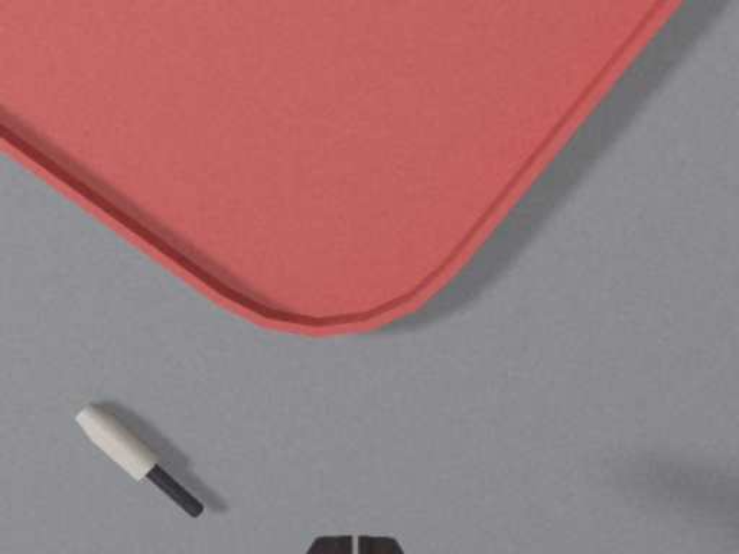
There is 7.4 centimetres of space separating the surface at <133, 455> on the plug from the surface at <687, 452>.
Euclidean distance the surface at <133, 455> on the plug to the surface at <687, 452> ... 7.4 centimetres.
